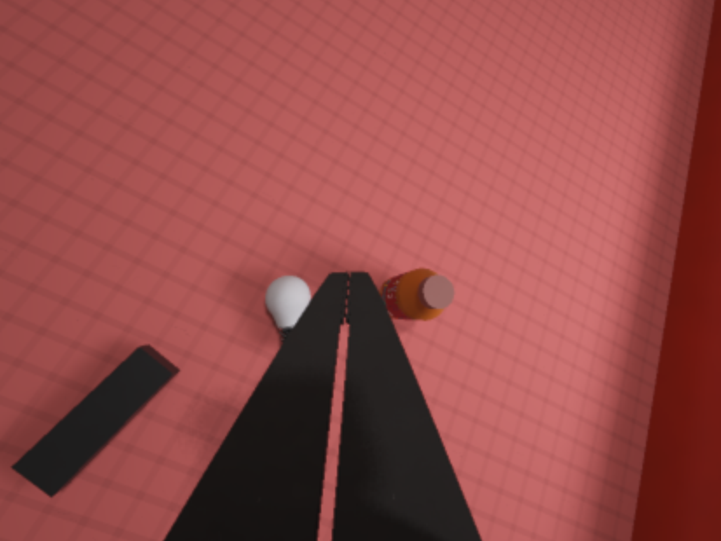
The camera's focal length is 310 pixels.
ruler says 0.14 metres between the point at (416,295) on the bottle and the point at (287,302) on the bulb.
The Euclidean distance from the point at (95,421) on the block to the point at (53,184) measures 0.257 metres.
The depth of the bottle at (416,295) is 0.324 metres.
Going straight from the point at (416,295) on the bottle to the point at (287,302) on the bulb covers 0.14 metres.
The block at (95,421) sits 0.324 metres from the camera.
